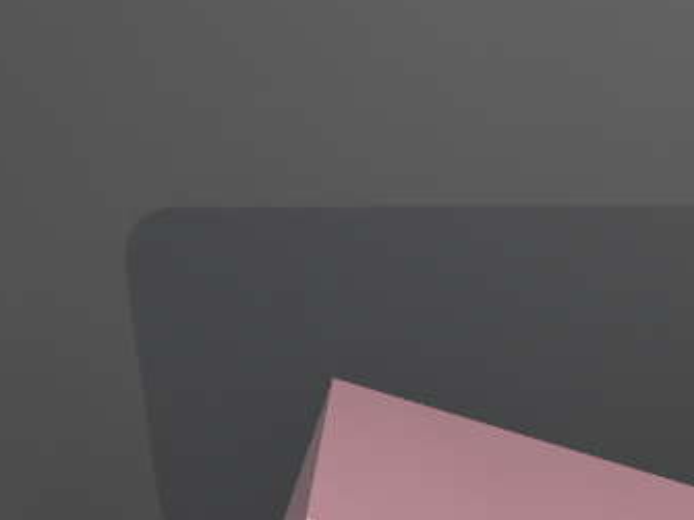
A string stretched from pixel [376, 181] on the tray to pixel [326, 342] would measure 2.1cm.
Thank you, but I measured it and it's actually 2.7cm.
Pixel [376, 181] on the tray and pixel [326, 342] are 2.7cm apart.
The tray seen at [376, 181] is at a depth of 11.8cm.
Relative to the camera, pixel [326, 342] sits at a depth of 12.7cm.
